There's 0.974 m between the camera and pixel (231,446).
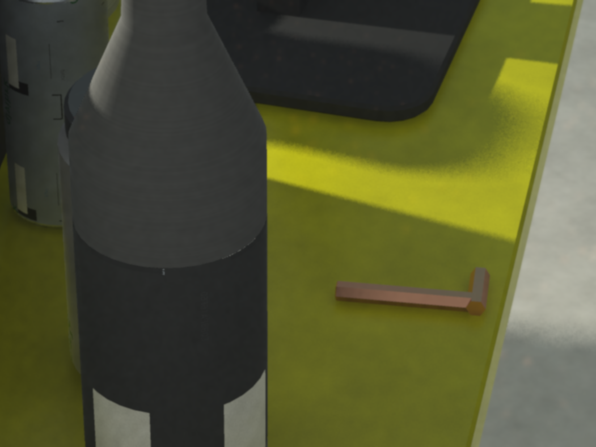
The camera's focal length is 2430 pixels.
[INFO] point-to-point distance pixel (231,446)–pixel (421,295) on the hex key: 0.2 m
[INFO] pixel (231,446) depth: 0.974 m
